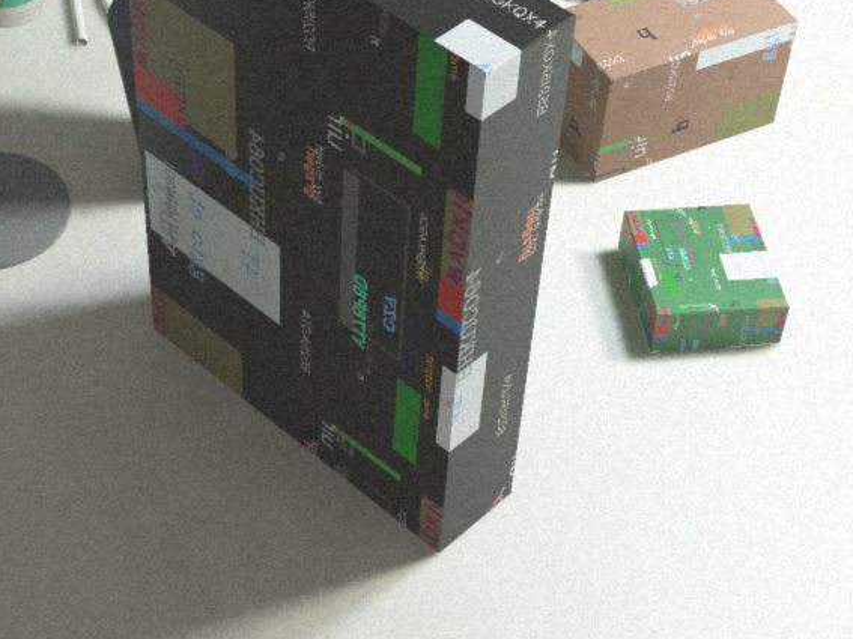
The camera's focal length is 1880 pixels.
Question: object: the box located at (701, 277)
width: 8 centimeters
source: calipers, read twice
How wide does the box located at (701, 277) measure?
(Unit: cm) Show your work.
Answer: Physical span ~ 8.0 cm (given)
Answer: 8.0 cm
